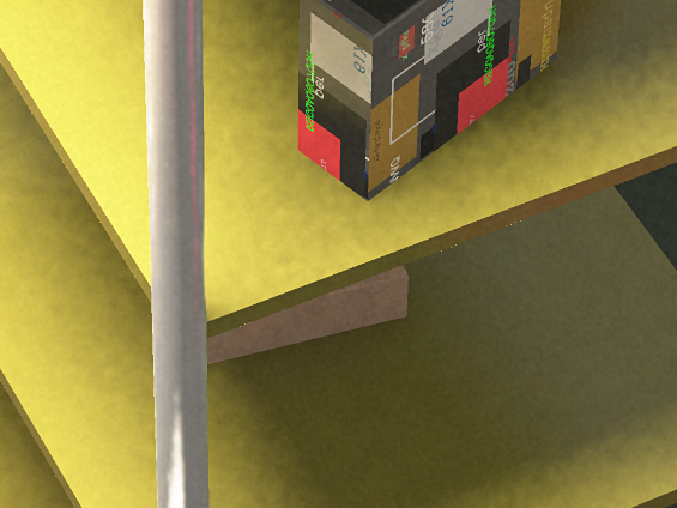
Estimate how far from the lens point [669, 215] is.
roughly 173 cm
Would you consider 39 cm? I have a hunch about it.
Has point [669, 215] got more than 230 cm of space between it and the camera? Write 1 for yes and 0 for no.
0
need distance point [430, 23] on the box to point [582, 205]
roughly 28 cm
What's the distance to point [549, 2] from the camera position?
roughly 126 cm
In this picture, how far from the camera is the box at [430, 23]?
roughly 121 cm
